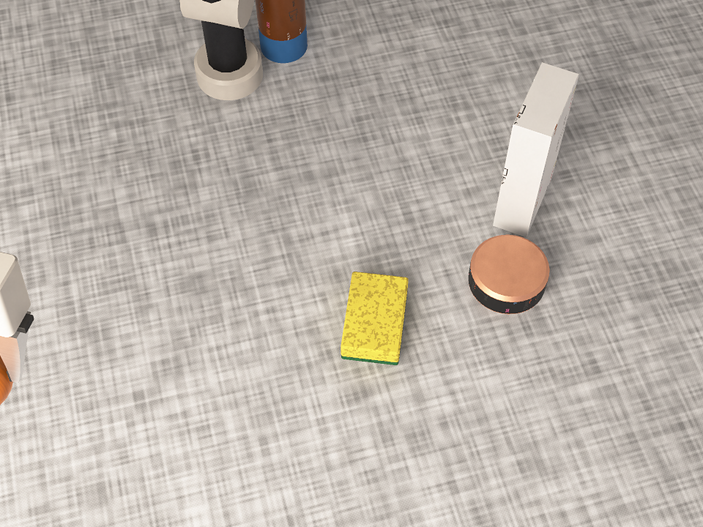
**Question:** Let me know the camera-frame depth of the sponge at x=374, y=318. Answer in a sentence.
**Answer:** The sponge at x=374, y=318 sits about 110.6 centimetres away.

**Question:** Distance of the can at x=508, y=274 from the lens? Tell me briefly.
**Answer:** 112.6 centimetres.

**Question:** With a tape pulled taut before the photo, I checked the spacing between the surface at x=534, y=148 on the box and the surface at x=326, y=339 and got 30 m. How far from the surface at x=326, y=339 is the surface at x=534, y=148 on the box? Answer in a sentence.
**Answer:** It looks closer to 29.6 centimetres, so I'd double-check that 30 m.

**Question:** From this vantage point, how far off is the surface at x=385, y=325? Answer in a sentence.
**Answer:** The surface at x=385, y=325 sits about 110.2 centimetres away.

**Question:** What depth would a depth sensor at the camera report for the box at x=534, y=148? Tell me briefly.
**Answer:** Maybe 106.2 centimetres.

